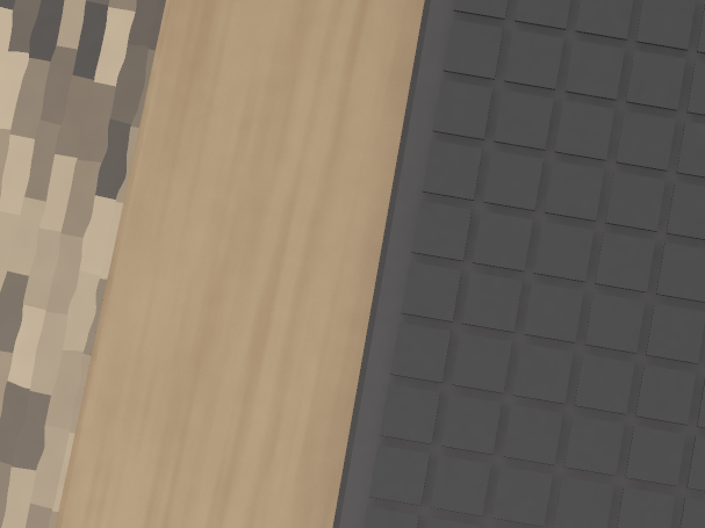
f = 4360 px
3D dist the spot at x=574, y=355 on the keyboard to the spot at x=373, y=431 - 0.07 meters
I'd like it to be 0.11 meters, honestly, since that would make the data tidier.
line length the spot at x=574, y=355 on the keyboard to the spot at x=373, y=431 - 0.07 meters
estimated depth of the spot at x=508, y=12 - 1.34 meters
